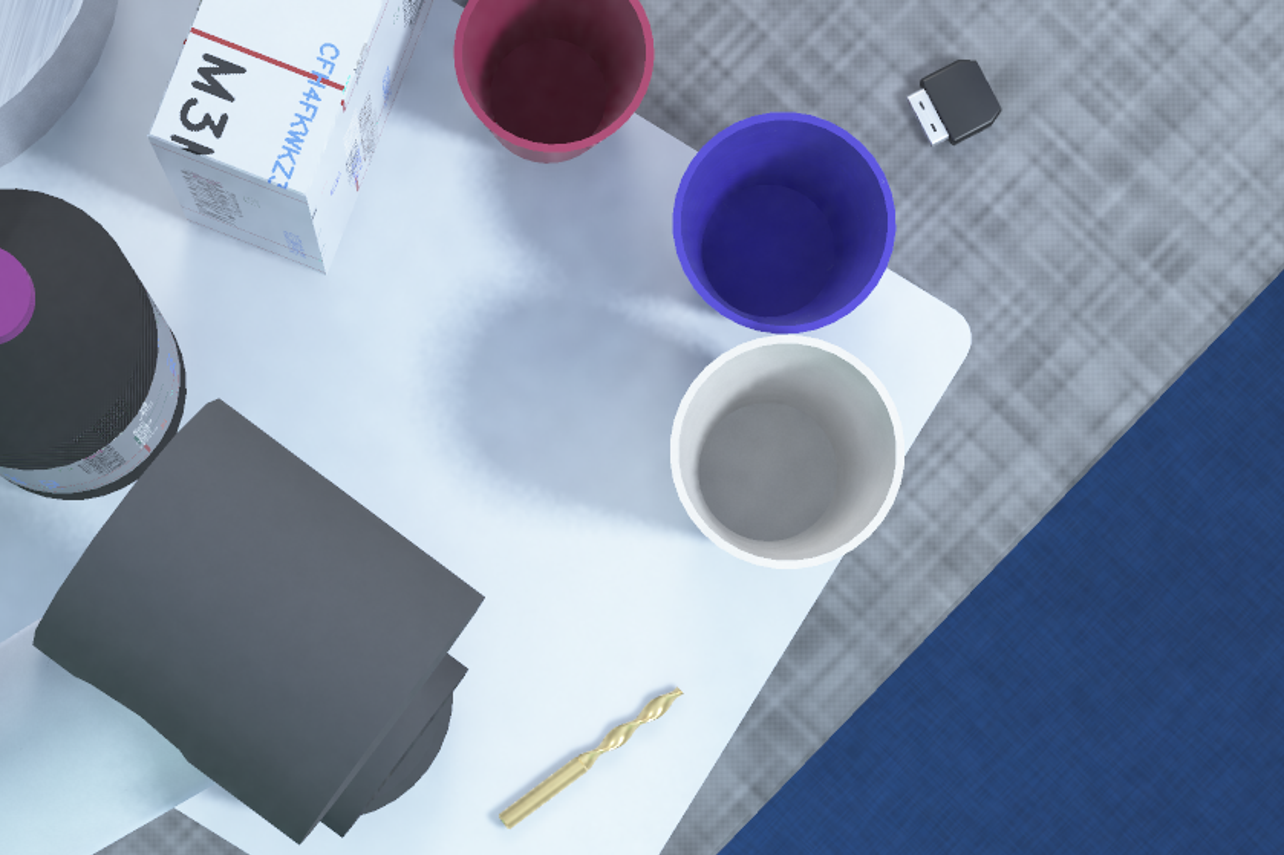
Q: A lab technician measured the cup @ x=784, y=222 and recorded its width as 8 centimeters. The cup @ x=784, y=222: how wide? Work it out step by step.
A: Physical span = 8.0 cm (from the question)
No estimate is needed, so the answer is 8.0 cm.
